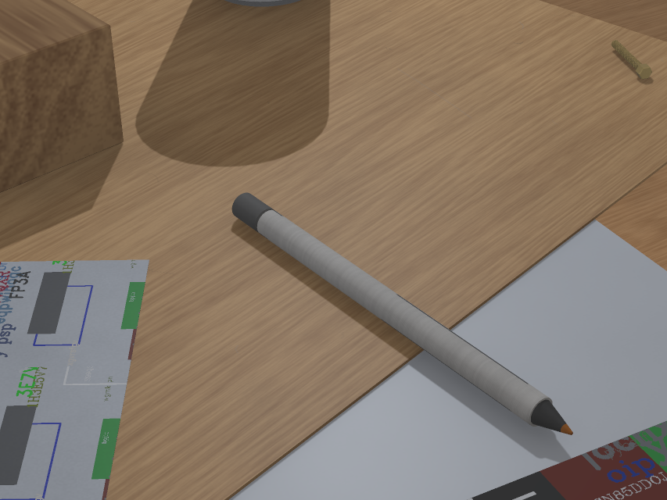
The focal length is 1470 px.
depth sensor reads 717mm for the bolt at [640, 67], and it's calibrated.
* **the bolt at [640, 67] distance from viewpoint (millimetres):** 717
